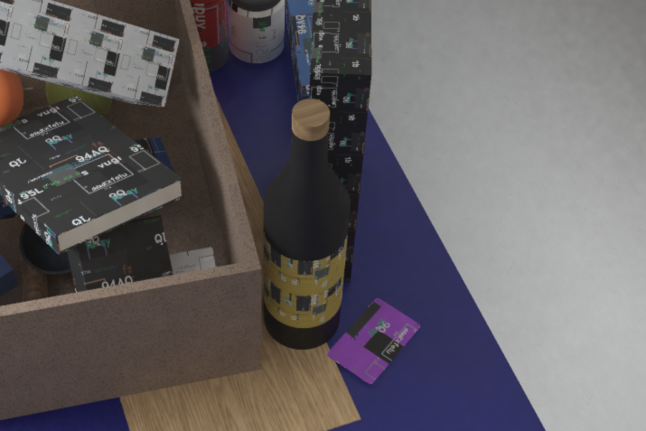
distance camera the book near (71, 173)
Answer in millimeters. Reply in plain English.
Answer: The camera is separated from the book near (71, 173) by 1074 mm.
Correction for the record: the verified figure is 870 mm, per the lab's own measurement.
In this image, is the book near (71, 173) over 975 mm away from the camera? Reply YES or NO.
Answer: NO.
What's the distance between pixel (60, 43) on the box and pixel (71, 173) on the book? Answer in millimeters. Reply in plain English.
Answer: The distance from pixel (60, 43) on the box to pixel (71, 173) on the book is 98 mm.
